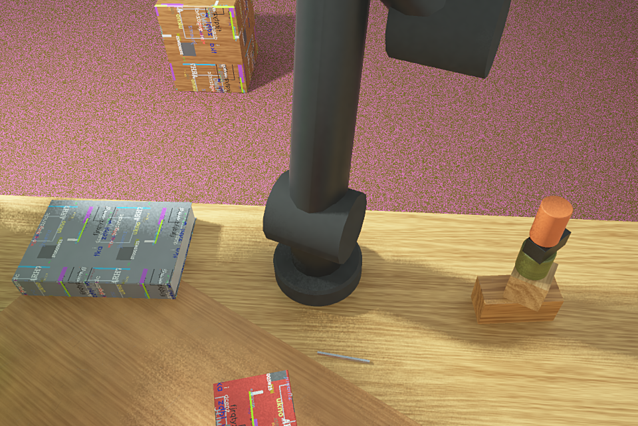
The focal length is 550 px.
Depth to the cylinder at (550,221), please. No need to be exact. Around 0.57 m
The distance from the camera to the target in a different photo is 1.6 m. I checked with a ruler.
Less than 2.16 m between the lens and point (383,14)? No
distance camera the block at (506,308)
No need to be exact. Around 0.69 m
